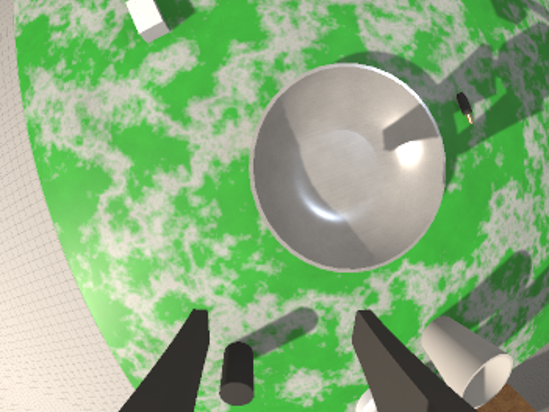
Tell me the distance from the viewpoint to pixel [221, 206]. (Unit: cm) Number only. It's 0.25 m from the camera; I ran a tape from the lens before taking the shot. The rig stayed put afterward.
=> 25
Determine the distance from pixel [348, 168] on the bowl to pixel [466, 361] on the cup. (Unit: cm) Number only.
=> 20.6
